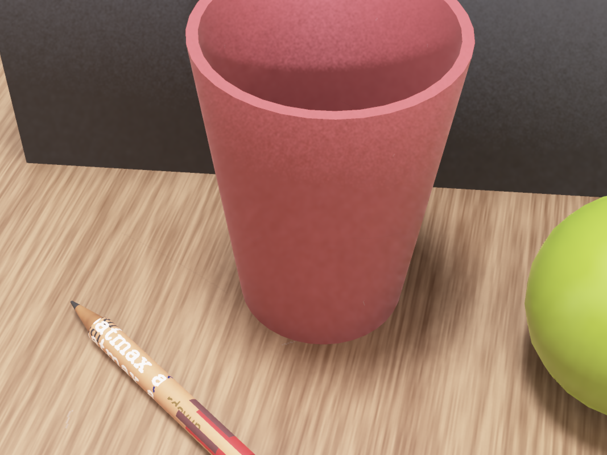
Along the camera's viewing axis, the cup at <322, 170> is 23 cm out.
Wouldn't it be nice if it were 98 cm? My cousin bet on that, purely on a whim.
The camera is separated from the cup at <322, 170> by 23 cm.
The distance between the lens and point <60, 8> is 30 cm.
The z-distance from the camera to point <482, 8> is 29 cm.
